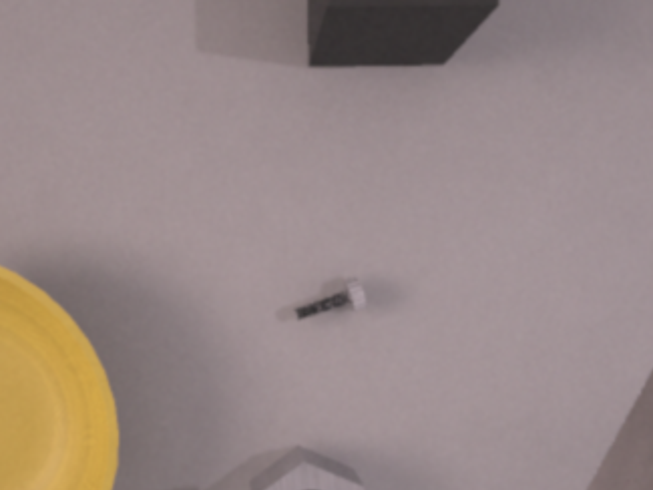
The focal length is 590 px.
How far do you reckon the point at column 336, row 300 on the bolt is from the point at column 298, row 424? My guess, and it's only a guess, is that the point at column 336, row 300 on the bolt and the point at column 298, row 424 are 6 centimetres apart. Roughly 4.8 centimetres
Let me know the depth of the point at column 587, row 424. Roughly 22.3 centimetres
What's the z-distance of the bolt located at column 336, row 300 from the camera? Roughly 20.5 centimetres
